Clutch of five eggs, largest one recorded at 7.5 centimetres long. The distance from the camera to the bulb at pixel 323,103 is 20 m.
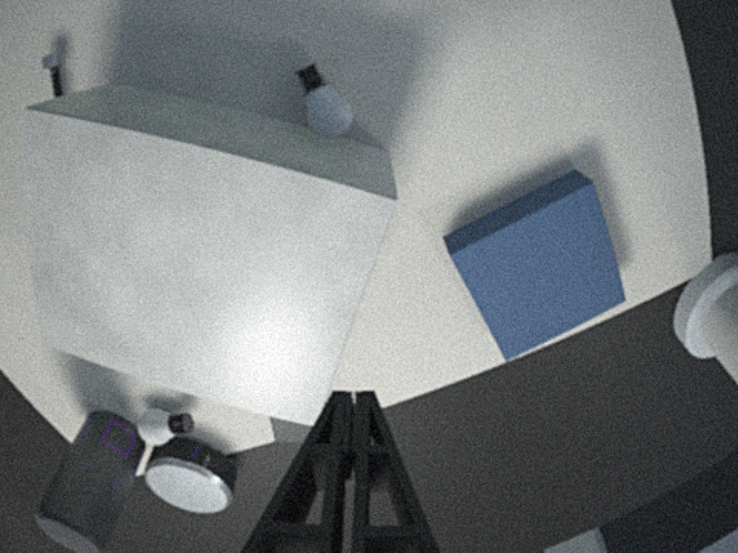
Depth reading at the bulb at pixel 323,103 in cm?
It looks closer to 20.1 centimetres, so I'd double-check that 20 m.
